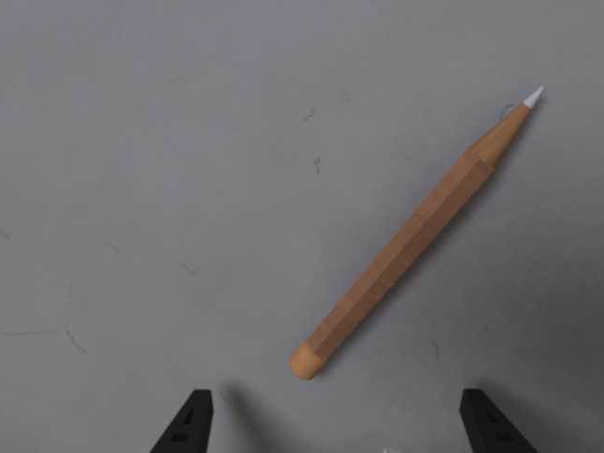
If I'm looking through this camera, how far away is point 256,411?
168mm
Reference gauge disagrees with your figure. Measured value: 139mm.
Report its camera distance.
139mm
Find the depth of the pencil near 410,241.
108mm
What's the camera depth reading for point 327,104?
102mm
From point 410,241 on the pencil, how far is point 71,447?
109mm
